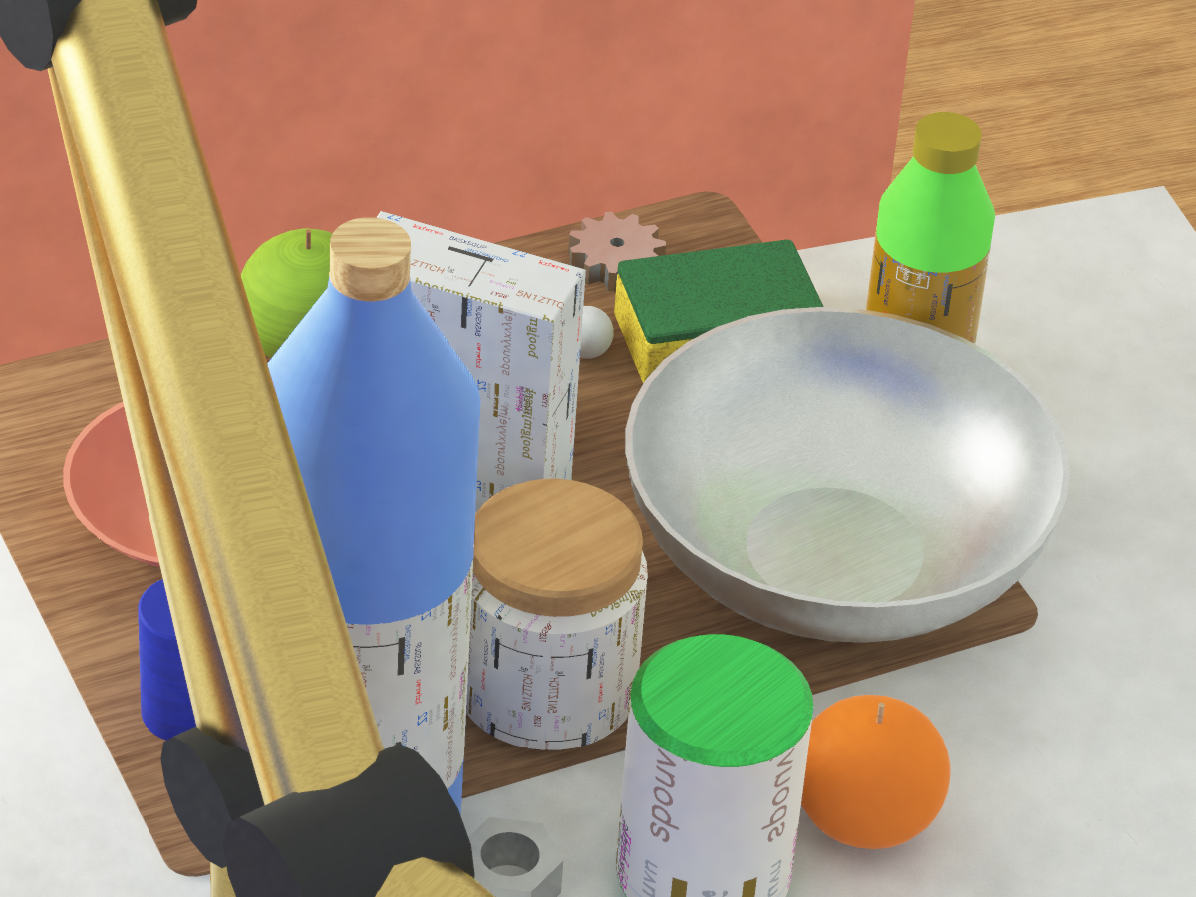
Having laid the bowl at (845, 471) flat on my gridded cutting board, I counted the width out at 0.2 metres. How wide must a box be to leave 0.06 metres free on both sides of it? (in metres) 0.32
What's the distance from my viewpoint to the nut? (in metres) 1.72
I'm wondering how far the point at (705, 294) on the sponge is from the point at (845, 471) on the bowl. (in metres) 0.12
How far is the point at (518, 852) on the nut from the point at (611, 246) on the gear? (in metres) 0.41
